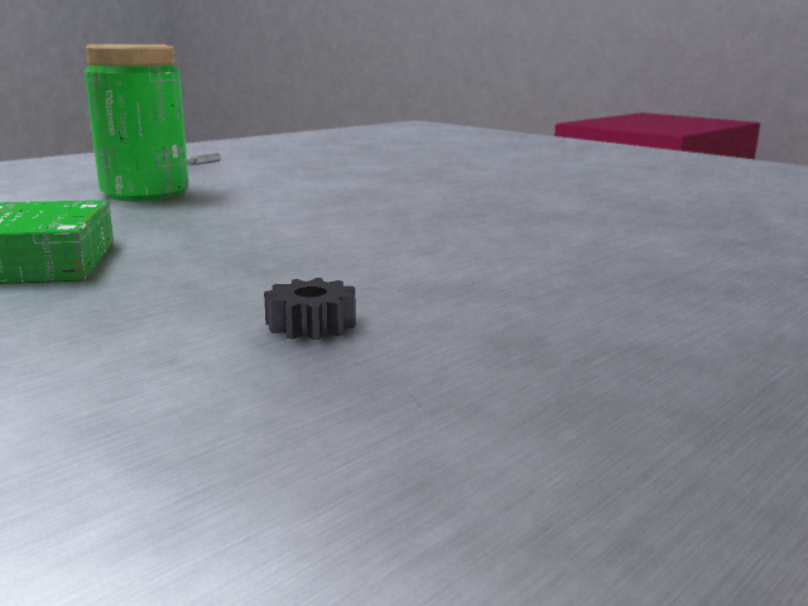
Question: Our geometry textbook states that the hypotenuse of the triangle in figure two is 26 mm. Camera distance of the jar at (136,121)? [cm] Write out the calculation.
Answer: True size ≈ 12.2 cm
Edge pixels: (129, 44), (143, 200)
Size in pixels = √((143 - 129)² + (200 - 44)²) = 157 px
Focal length ≈ 770 px
Distance = focal length · true size / size in pixels = 770 · 12.2 / 157 = 59.8 cm
